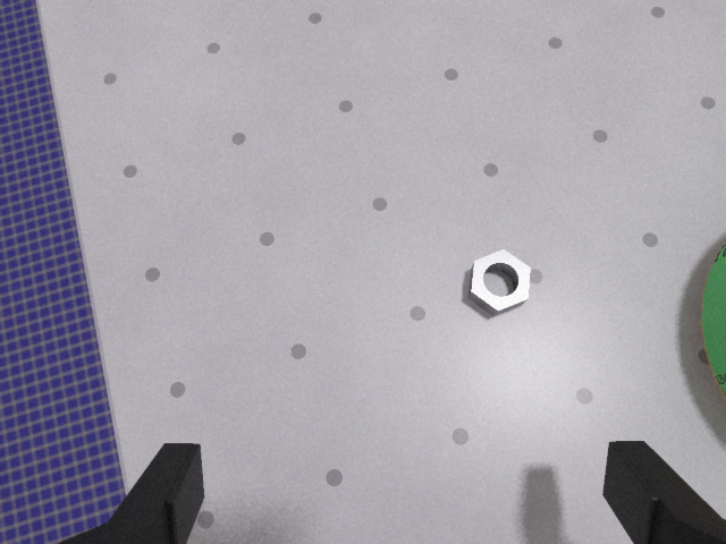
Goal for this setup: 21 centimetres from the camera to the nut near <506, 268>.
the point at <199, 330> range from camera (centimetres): 18
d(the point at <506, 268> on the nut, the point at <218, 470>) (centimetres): 10
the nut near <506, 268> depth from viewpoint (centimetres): 18
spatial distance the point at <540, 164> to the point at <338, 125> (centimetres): 7
